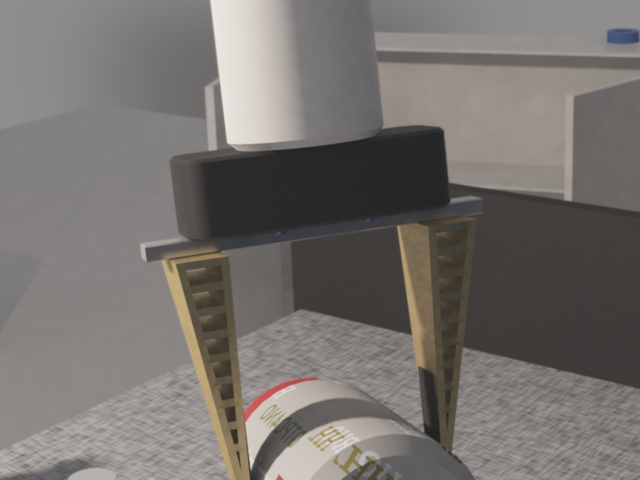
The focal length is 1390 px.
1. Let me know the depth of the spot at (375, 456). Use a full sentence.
The spot at (375, 456) is at a depth of 0.475 meters.
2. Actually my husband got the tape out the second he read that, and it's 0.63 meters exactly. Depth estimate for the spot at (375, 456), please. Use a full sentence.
The z-distance from the camera to the spot at (375, 456) is 0.63 meters.
